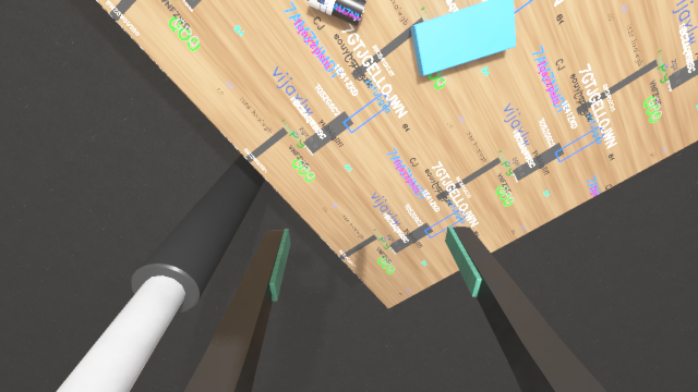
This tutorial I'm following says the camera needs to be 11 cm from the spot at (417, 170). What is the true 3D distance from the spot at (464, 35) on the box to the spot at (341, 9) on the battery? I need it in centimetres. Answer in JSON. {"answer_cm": 11.7}
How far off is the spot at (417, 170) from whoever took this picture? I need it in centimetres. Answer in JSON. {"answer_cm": 37.3}
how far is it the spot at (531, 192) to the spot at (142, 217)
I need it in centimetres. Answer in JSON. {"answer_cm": 146.5}
